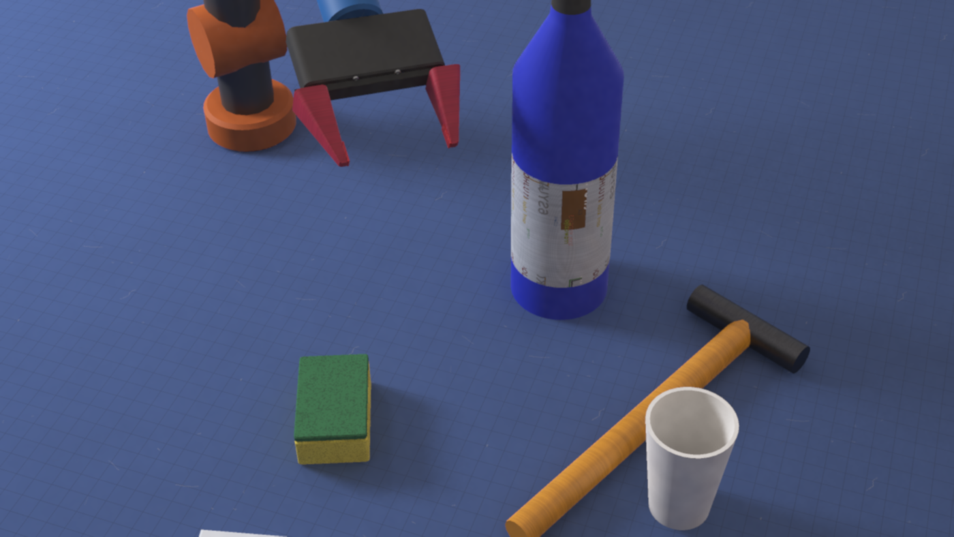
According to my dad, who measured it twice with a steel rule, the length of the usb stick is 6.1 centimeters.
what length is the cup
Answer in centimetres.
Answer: That's around 11 centimetres.
